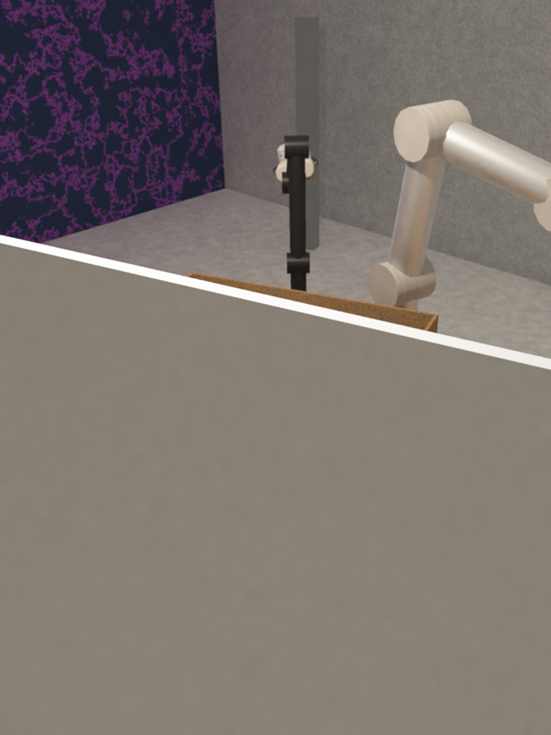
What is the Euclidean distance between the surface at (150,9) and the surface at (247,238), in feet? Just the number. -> 5.3
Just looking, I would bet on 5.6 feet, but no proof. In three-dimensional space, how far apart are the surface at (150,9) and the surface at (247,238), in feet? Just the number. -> 5.3
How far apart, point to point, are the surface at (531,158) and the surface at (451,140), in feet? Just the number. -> 0.5
